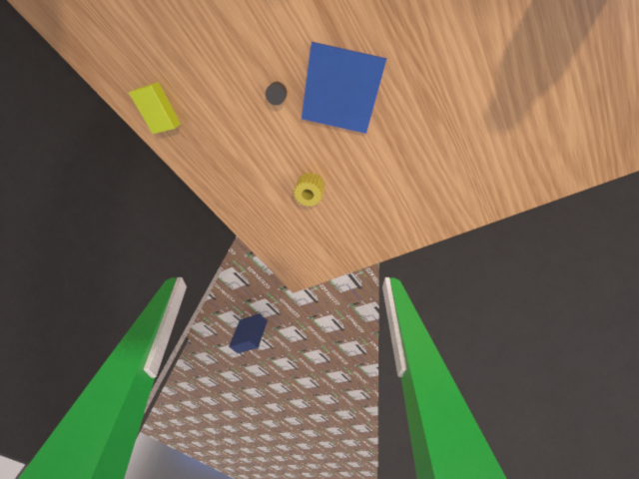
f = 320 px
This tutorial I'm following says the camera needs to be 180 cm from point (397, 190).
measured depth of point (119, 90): 32 cm
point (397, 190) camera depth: 35 cm
